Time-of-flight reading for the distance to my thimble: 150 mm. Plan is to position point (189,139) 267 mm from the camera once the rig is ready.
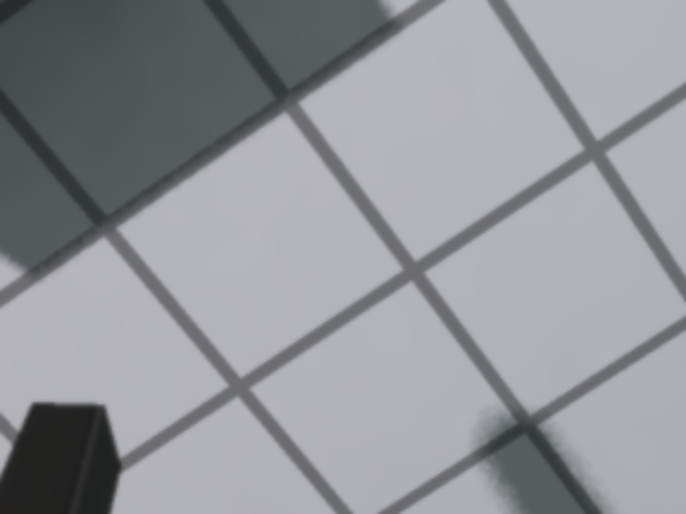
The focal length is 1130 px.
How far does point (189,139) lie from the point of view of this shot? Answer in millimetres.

236 mm

